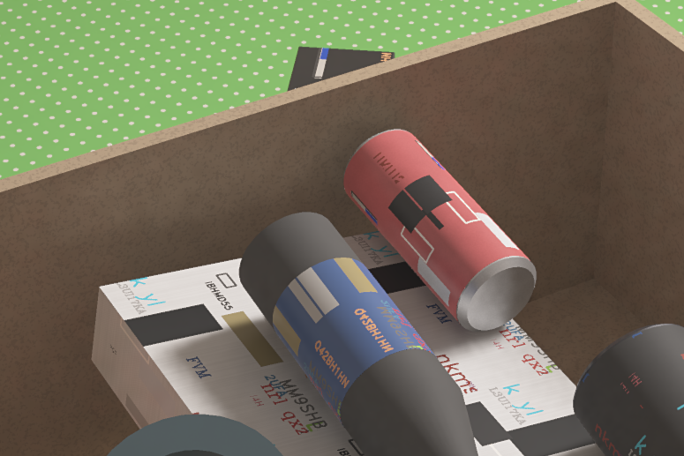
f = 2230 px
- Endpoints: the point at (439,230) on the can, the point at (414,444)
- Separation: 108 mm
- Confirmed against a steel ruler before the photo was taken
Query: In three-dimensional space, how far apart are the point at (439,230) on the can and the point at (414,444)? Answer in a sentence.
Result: It comes to 108 mm.
